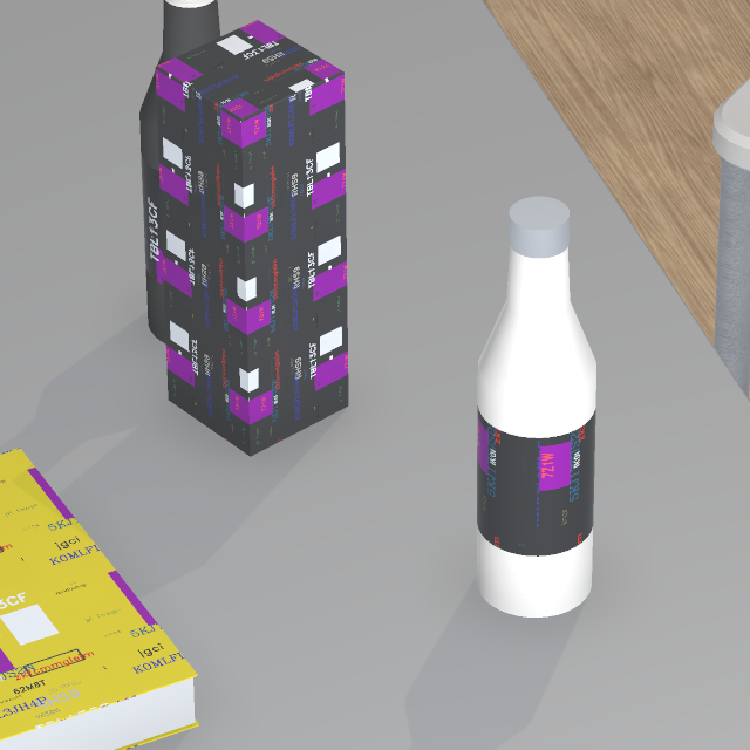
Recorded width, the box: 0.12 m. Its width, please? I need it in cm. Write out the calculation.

Actual span = 12.0 cm (given)
No estimate is needed, so the answer is 12.0 cm.
